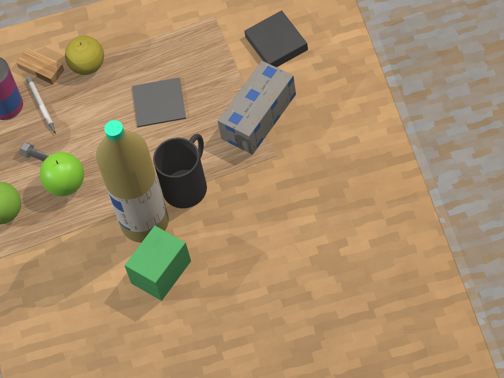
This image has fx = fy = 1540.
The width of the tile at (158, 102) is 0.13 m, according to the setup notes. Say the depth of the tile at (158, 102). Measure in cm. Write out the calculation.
True size ≈ 13.0 cm (given)
Opposite edges: (134, 106), (182, 98)
Size in pixels = √((182 − 134)² + (106 − 98)²) = 49 px
Distance = focal length × true size / size in pixels = 1540 × 13.0 / 49 = 408.6 cm
